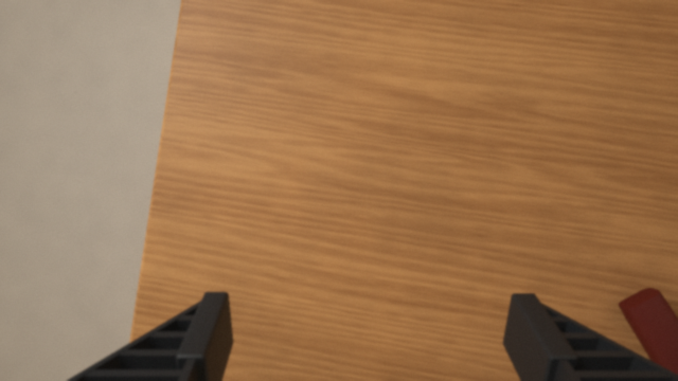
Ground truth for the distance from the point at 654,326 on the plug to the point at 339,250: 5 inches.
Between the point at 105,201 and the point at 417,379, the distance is 43.2 inches.
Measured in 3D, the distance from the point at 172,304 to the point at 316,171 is 3.5 inches.
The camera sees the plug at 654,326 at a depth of 7 inches.
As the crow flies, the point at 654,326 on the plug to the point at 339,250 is 5 inches.
